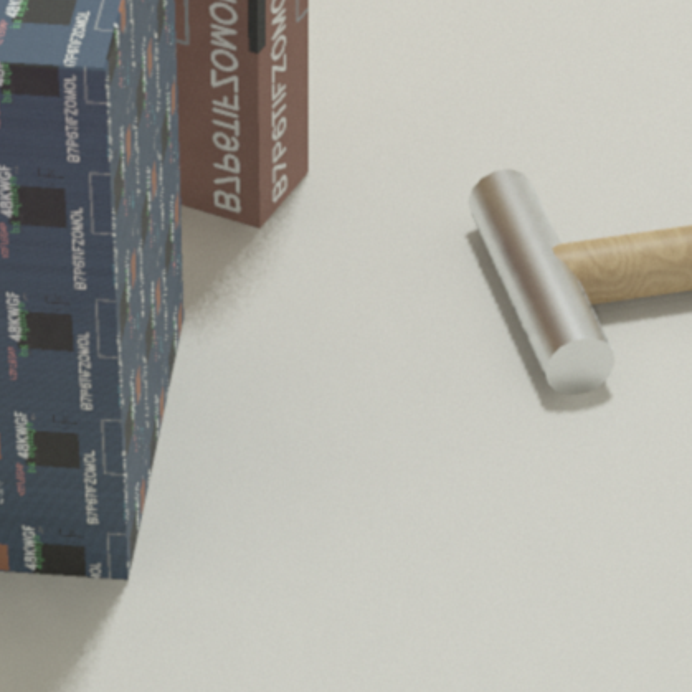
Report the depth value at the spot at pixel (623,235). 137.2 cm.
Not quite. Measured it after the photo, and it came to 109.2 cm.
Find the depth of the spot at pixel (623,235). 109.2 cm.
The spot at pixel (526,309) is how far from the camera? 106.9 cm.
